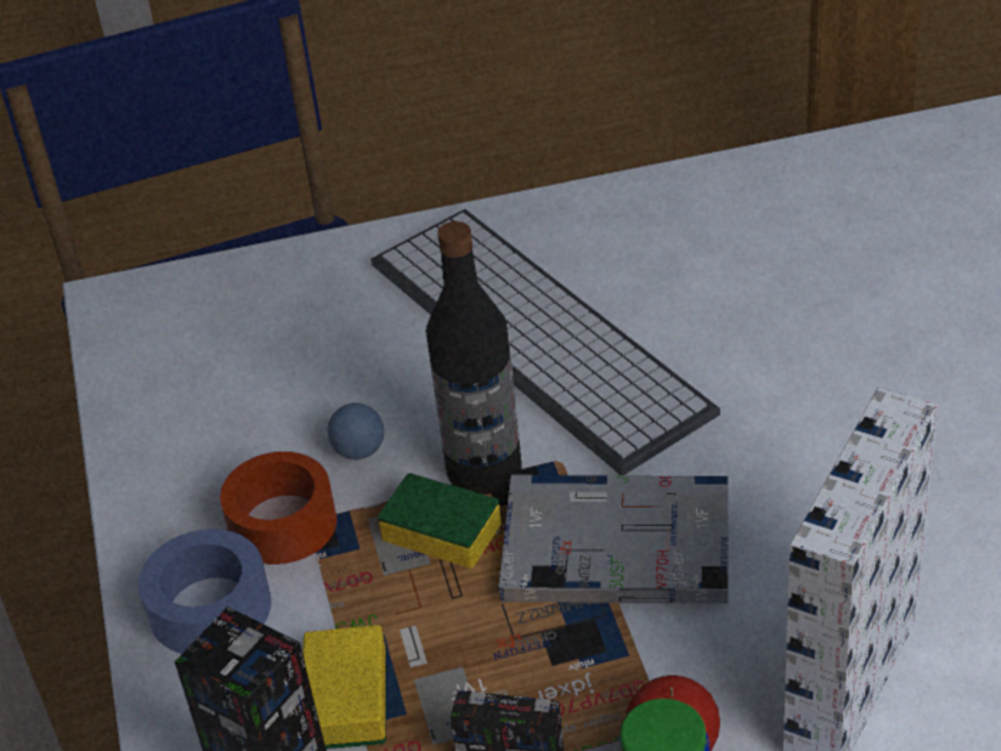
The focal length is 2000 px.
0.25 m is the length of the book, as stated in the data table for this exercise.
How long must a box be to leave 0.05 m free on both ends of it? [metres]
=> 0.35 m.
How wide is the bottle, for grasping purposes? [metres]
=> 0.09 m.
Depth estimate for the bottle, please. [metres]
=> 2.18 m.
